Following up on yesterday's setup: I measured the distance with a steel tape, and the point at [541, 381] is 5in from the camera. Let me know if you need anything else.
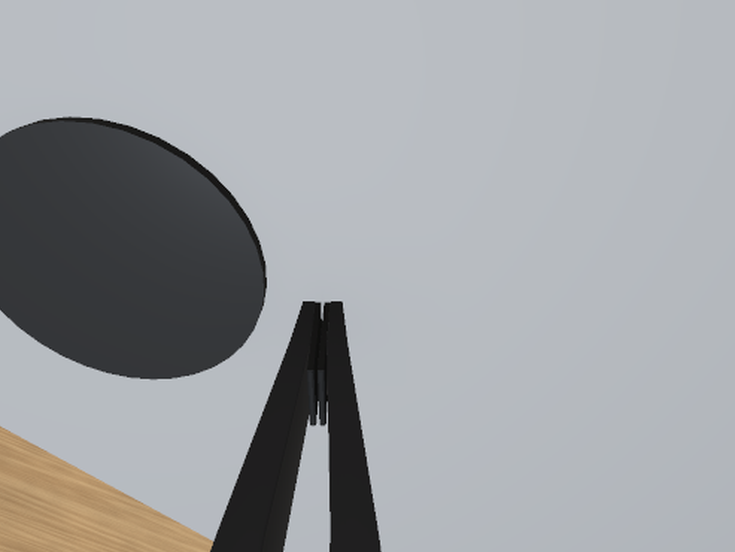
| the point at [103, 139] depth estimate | 3.6in. |
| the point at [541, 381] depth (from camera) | 5in. |
